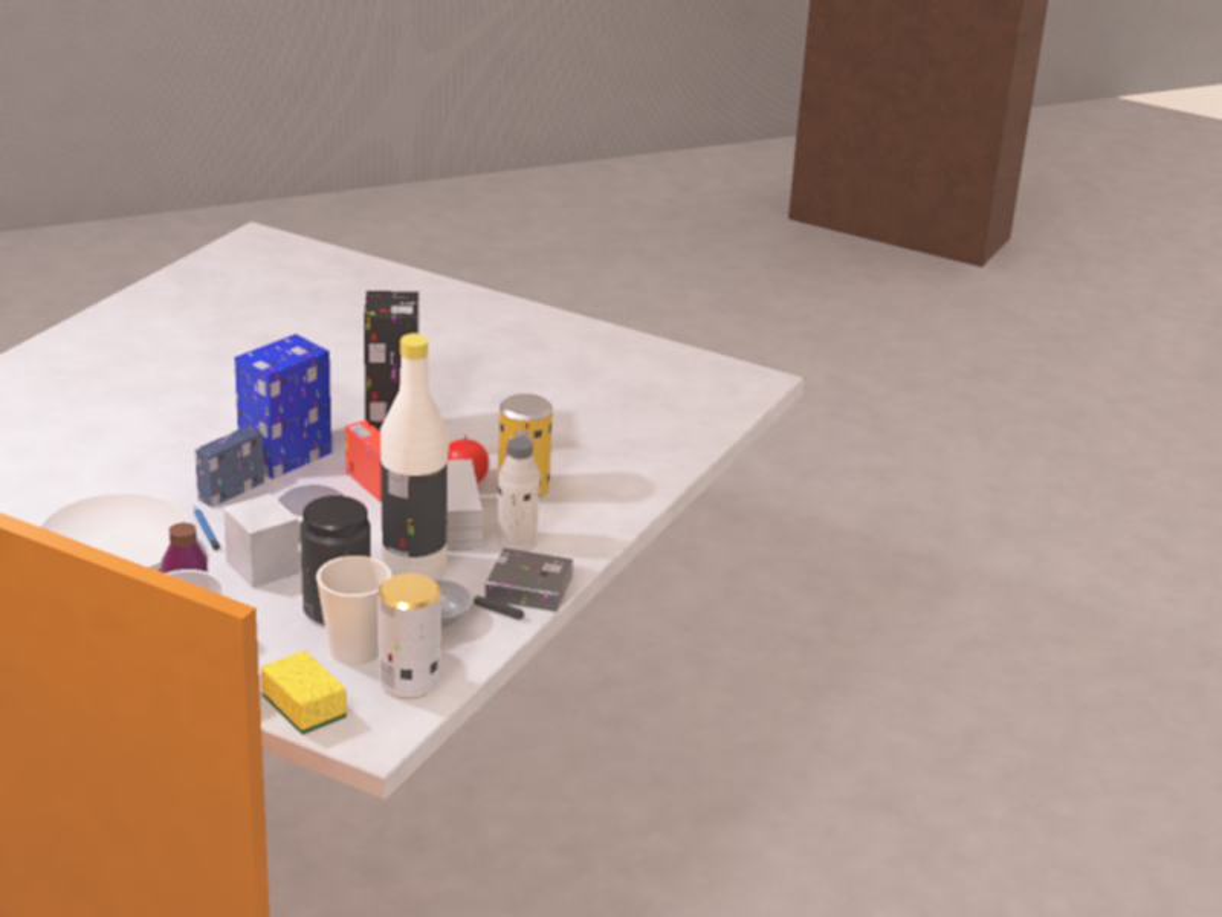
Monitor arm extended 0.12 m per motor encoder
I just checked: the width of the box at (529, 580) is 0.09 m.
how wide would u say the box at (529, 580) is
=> 0.09 m.
